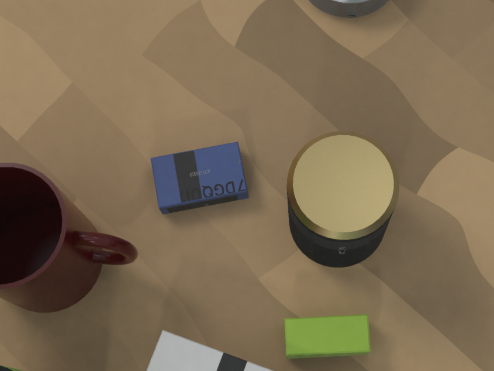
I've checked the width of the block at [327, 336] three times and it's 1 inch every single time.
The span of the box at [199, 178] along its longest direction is 2.4 inches.
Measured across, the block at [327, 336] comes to 1 inch.
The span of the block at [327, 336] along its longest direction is 2.1 inches.
